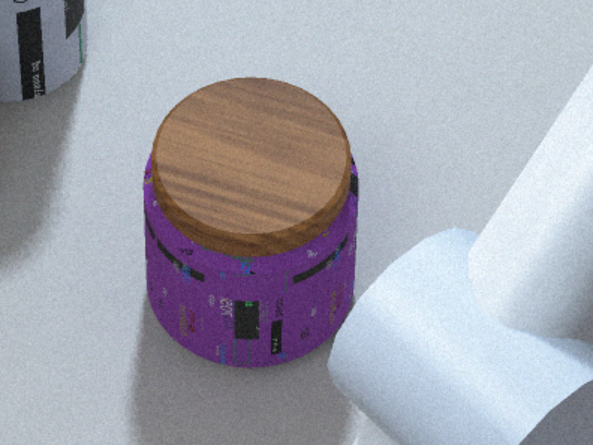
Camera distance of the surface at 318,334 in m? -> 1.58
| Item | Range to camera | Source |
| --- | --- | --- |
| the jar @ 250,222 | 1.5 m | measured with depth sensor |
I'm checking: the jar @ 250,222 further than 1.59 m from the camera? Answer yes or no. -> no
